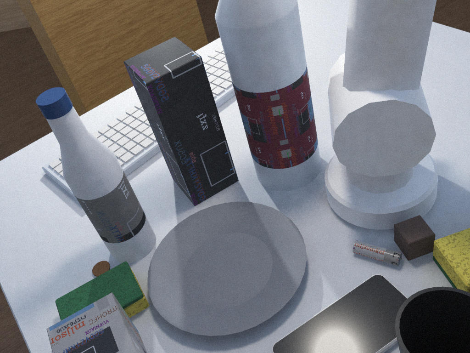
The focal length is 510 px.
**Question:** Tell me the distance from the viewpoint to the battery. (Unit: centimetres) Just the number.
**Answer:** 54.4

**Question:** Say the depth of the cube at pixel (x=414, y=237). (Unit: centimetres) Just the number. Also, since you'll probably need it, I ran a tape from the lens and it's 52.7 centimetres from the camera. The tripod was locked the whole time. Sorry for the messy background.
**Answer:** 52.7

